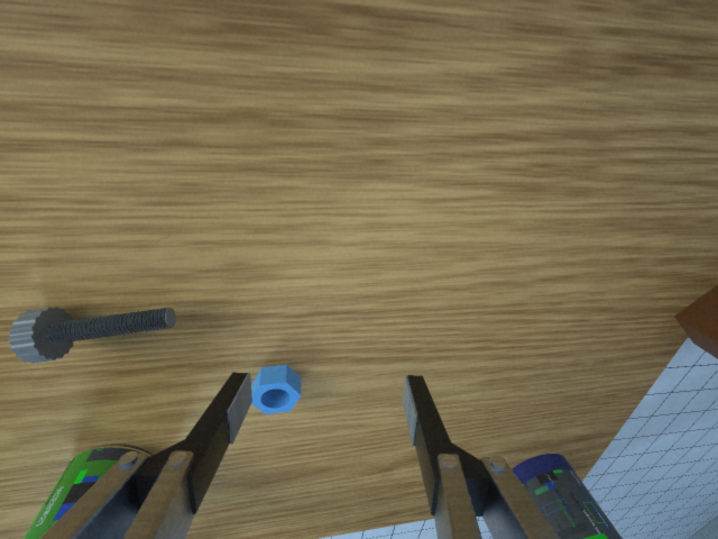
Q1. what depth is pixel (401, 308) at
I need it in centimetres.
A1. 18.6cm

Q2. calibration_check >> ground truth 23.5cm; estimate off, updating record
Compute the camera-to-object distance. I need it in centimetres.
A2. 23.5cm

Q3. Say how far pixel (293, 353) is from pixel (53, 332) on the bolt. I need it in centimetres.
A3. 13.9cm

